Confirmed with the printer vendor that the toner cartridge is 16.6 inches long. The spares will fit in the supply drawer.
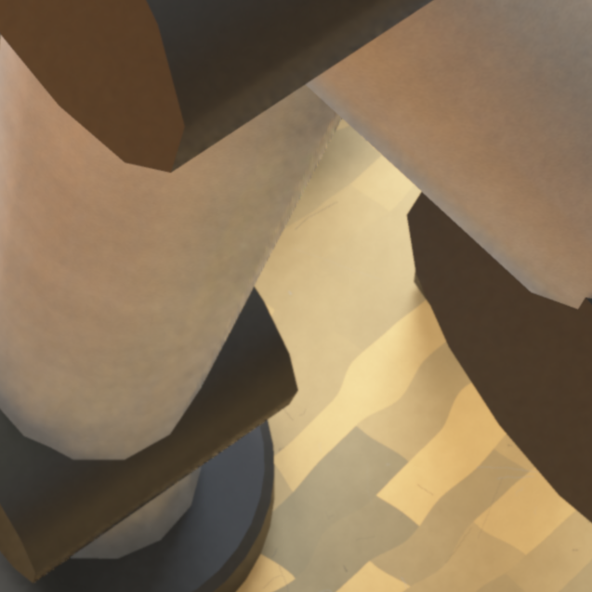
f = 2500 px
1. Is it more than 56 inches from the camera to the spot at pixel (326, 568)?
No
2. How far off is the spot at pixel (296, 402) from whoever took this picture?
It's roughly 40 inches from the lens.
